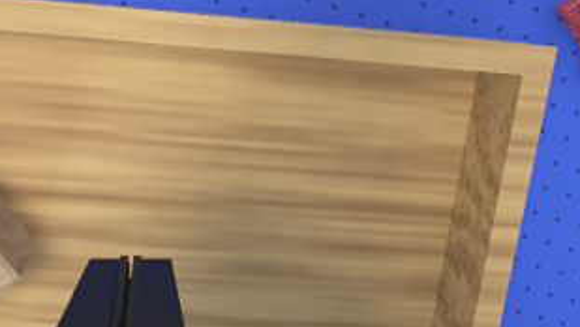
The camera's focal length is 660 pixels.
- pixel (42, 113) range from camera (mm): 180
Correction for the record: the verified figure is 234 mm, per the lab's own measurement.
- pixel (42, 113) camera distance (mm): 234
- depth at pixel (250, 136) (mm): 253
